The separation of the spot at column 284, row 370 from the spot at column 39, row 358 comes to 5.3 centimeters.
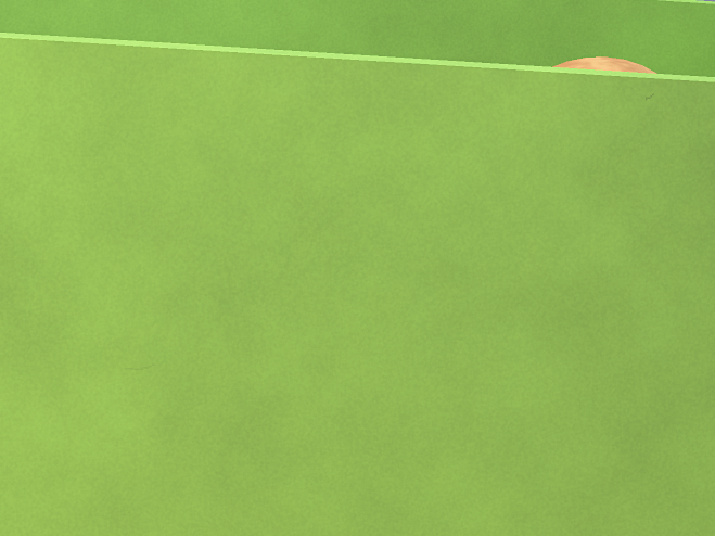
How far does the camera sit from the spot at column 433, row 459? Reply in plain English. That's 77.3 centimeters.
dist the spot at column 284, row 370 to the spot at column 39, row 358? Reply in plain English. It's 5.3 centimeters, as stated.
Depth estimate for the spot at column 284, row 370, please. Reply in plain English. The depth is 76.3 centimeters.
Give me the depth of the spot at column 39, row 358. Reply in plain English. It's 75.1 centimeters away.
